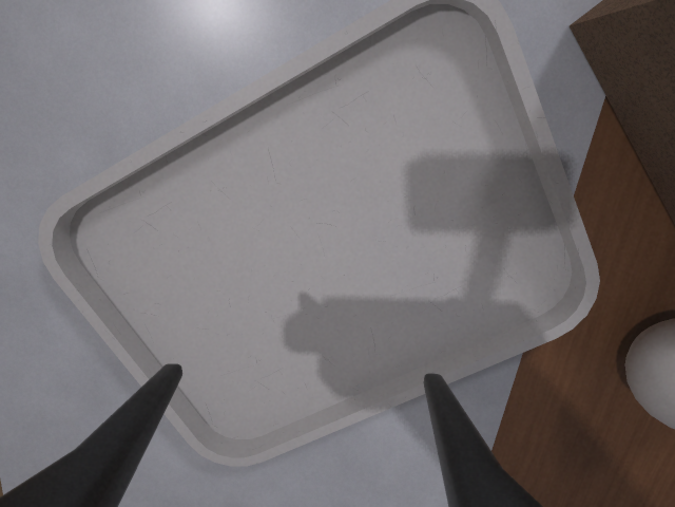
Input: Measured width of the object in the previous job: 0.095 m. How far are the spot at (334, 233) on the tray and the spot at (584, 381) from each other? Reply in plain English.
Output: The distance is about 0.171 m.
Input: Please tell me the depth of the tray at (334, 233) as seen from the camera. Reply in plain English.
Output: I'd estimate 0.219 m.
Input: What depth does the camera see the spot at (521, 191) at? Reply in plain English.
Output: The camera is 0.211 m from the spot at (521, 191).
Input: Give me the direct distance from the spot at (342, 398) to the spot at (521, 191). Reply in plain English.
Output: It comes to 0.149 m.
